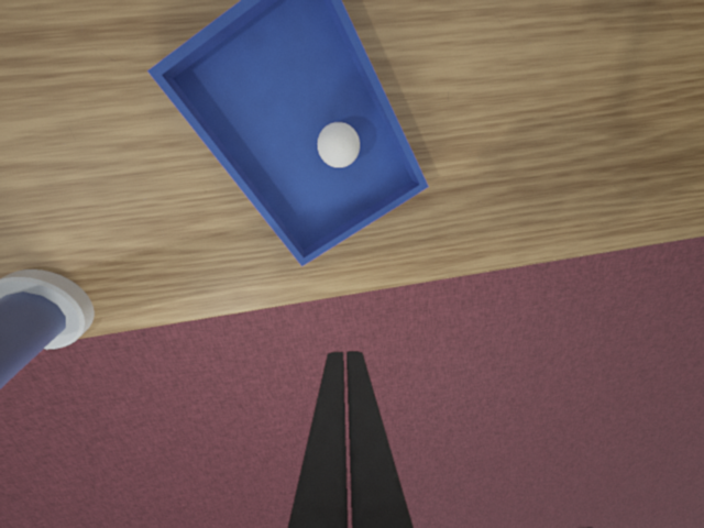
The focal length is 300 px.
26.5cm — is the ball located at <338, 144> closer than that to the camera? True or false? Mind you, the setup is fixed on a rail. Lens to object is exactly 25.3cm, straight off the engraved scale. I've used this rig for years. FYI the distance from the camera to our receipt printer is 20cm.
True.
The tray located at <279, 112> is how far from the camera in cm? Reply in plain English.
26.9cm.
